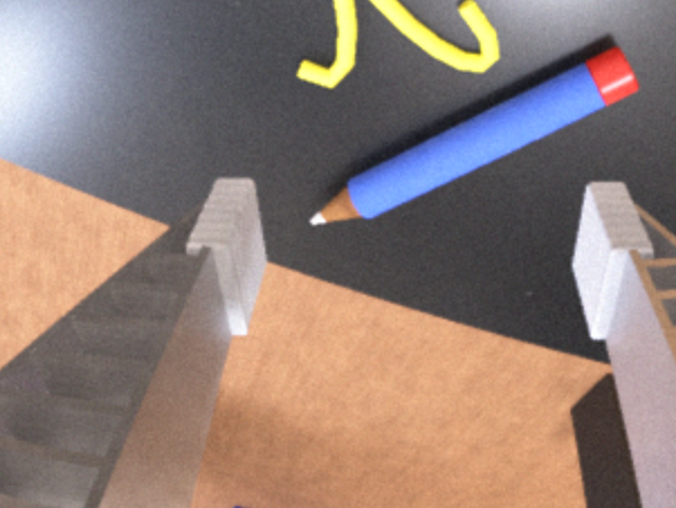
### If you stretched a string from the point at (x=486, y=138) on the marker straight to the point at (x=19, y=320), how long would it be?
157.7 centimeters

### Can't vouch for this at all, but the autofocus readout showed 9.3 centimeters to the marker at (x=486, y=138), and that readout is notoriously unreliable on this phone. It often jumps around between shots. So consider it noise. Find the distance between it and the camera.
24.5 centimeters

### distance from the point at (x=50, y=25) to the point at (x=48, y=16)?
0.4 centimeters

